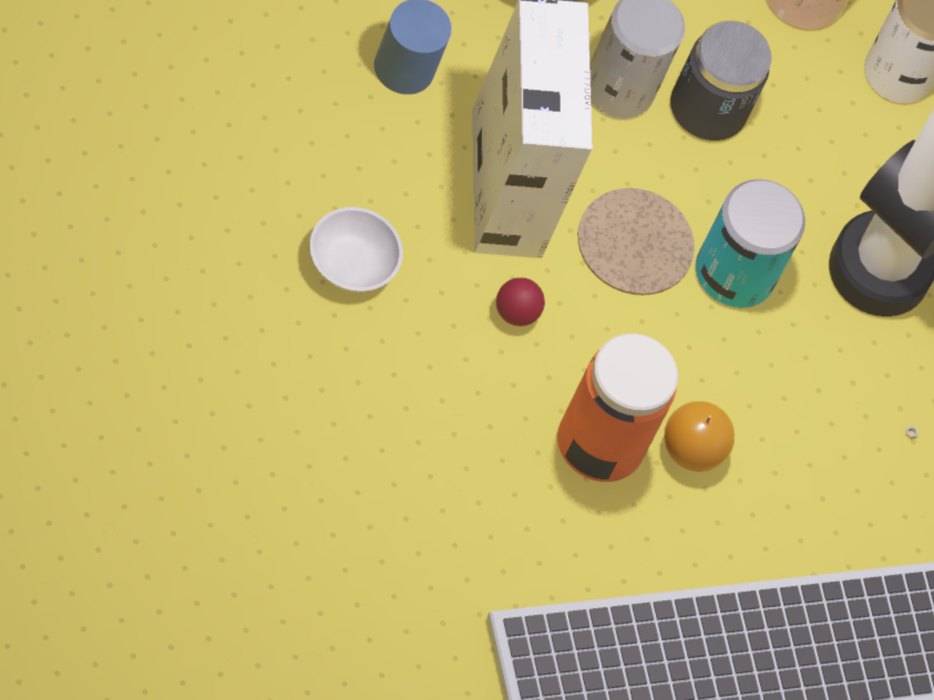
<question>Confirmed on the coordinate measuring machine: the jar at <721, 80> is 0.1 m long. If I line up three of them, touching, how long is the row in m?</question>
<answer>0.3 m.</answer>
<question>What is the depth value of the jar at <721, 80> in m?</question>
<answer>4.58 m.</answer>
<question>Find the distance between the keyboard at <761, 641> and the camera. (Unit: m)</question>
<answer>4.44 m.</answer>
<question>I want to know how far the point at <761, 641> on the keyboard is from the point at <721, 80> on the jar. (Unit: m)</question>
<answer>0.44 m.</answer>
